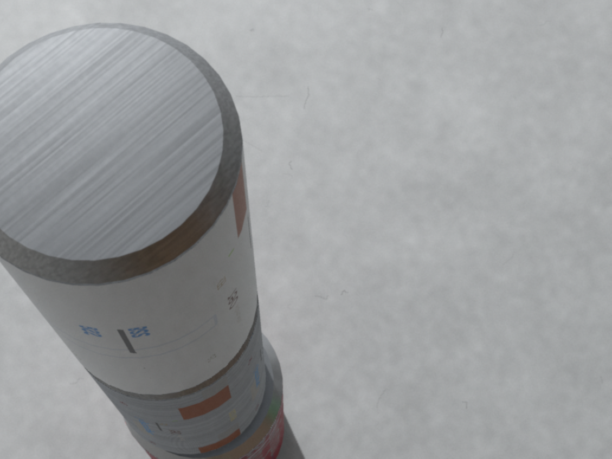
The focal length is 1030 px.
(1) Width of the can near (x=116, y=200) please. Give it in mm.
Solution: Approximately 66 mm.
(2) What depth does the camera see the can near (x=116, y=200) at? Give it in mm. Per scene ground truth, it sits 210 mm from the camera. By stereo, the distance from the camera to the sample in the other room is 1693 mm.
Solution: That's 210 mm.
